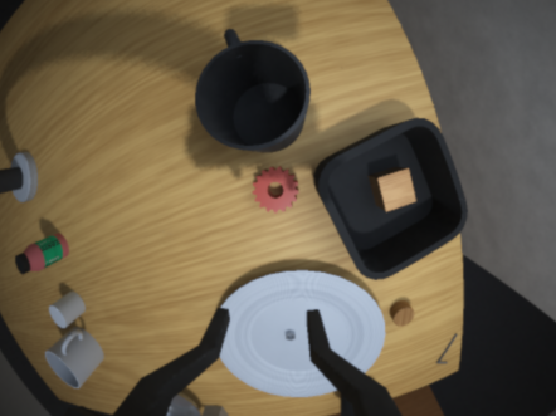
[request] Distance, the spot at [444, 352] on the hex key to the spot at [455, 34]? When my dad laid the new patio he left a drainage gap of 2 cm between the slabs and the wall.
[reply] 63.9 cm.
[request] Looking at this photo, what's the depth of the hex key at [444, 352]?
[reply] 30.8 cm.
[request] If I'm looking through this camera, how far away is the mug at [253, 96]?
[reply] 25.7 cm.
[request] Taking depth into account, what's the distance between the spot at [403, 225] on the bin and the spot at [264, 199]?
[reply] 16.4 cm.
